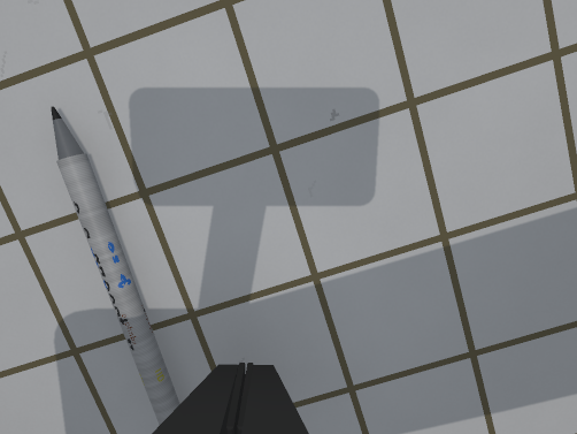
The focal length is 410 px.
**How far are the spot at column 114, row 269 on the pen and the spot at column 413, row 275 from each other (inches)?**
3.6 inches

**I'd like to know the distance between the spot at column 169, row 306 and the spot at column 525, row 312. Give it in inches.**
4.5 inches

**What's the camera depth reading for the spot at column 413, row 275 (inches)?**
5.1 inches

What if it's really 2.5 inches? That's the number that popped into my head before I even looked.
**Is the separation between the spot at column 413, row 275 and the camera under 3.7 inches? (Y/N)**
N

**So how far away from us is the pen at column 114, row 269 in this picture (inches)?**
4.6 inches

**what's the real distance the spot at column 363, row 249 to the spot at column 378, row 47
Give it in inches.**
2.3 inches

